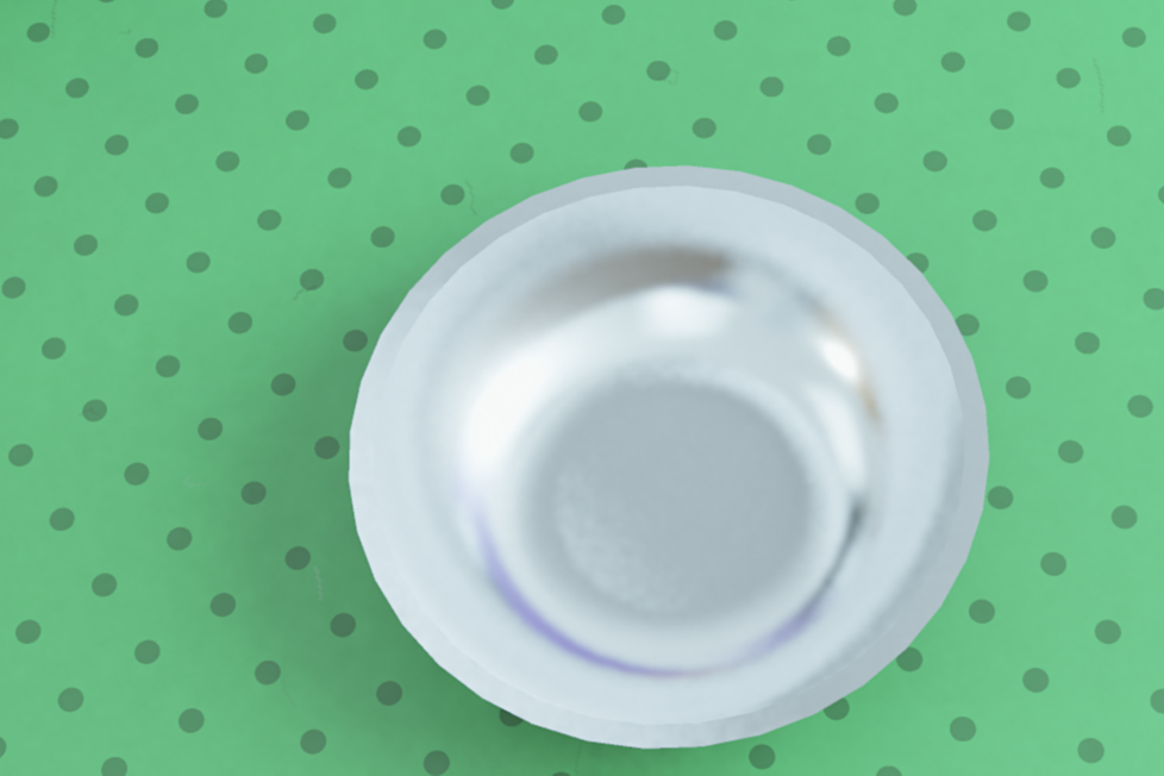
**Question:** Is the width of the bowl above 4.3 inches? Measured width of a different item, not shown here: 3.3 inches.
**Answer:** No.

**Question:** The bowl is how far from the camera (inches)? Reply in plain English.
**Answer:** I'd say 16.9 inches.

